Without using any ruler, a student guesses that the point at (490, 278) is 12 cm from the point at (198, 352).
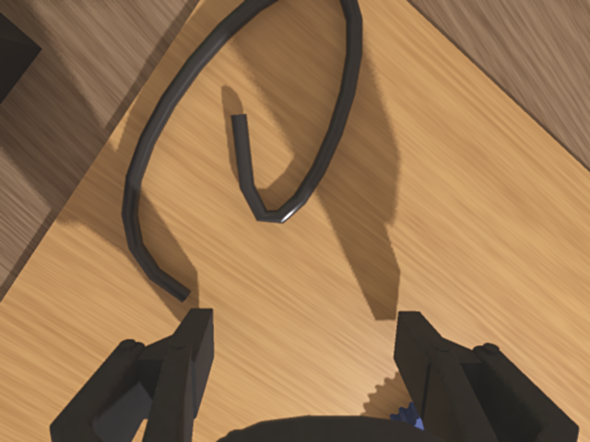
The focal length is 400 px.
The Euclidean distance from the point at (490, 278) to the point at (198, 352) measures 11.2 cm.
